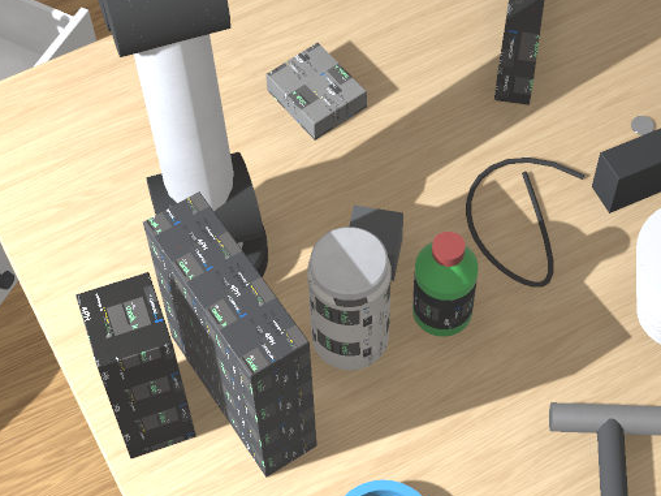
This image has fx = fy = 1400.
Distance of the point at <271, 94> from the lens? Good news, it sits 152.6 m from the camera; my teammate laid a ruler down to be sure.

About 152.6 centimeters, going by the photo. Is 152.6 m a typo?

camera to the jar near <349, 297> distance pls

Approximately 123 centimeters.

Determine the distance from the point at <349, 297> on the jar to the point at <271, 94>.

Approximately 37.2 centimeters.

